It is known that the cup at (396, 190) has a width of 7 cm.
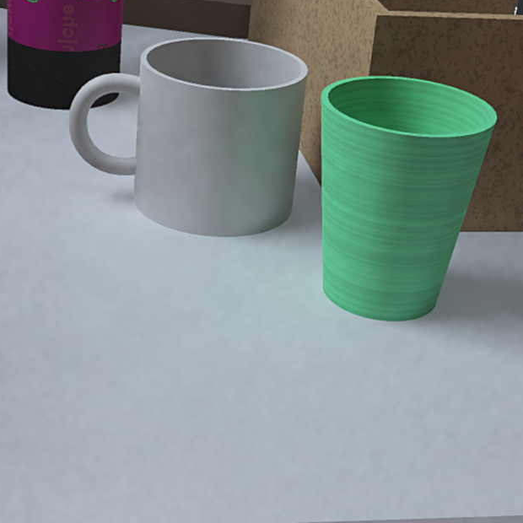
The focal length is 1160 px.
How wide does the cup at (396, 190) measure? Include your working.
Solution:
Real span = 7.0 cm (from the question)
Answer: 7.0 cm
